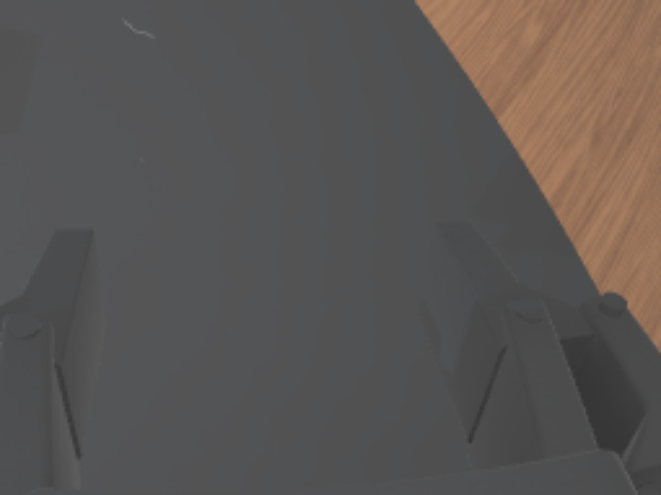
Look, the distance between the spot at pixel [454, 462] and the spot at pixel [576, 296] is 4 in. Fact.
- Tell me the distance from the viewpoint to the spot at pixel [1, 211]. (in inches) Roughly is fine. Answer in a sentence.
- The camera is 7 in from the spot at pixel [1, 211].
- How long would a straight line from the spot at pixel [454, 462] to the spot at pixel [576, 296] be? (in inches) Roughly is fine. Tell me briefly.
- 4 in
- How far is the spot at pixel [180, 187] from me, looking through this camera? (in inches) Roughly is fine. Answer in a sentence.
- It's 8 in away.
